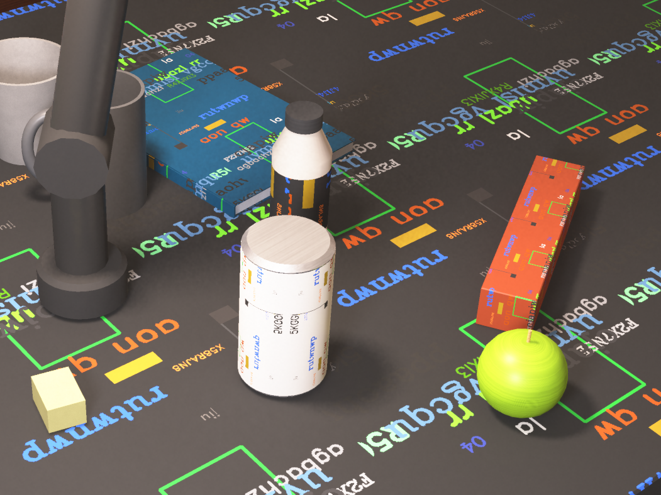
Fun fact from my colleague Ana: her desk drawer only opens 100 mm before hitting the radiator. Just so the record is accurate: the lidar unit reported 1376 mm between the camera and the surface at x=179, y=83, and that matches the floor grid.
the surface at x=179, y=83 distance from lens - 1376 mm
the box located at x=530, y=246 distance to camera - 1154 mm
